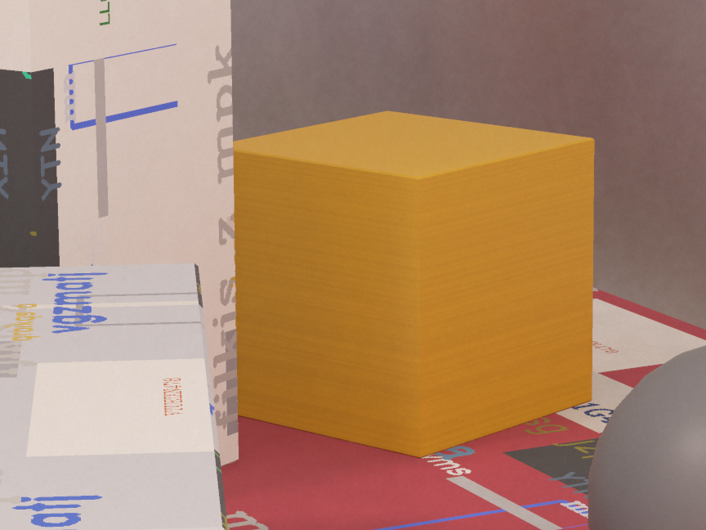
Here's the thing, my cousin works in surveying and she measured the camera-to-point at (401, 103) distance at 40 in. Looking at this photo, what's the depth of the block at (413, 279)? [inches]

25 in

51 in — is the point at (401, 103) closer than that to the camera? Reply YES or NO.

YES

